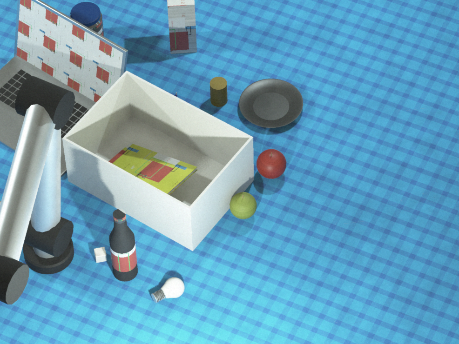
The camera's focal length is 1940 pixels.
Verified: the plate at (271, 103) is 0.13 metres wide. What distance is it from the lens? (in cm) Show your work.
Physical span ≈ 13.0 cm (as stated)
Endpoints: (239, 103), (302, 103)
Apparent span = 302 - 239 = 63 px
Depth = focal length · physical span / apparent span = 1940 · 13.0 / 63 = 400.3 cm
